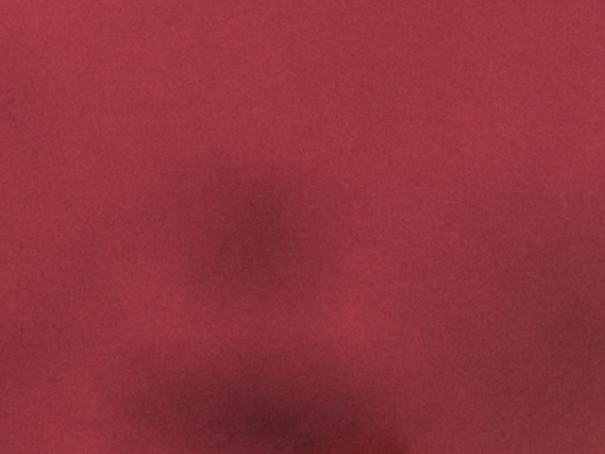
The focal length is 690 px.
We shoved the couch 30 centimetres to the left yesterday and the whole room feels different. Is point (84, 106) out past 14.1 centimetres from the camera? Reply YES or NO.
YES
